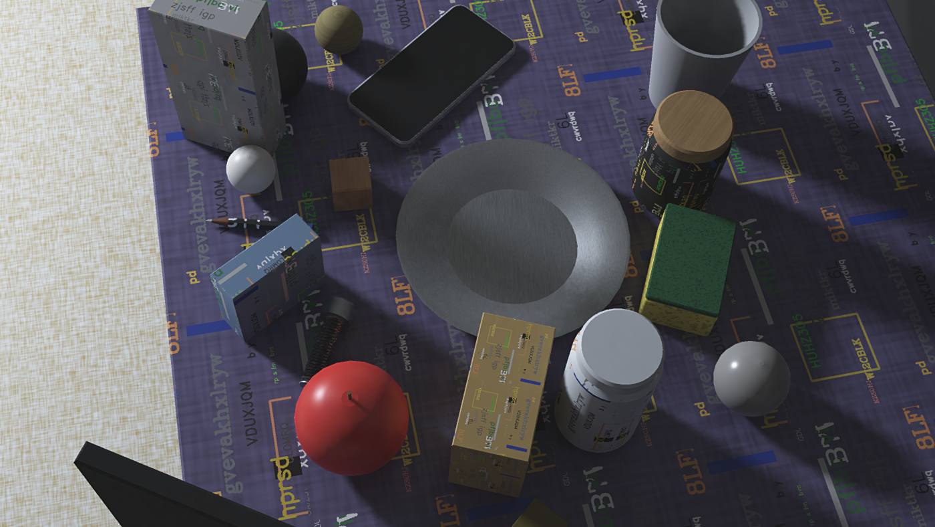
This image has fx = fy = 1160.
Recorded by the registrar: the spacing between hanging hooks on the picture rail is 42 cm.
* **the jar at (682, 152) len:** 10 cm.
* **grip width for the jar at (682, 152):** 6 cm.
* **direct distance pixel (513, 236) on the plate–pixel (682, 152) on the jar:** 16 cm.
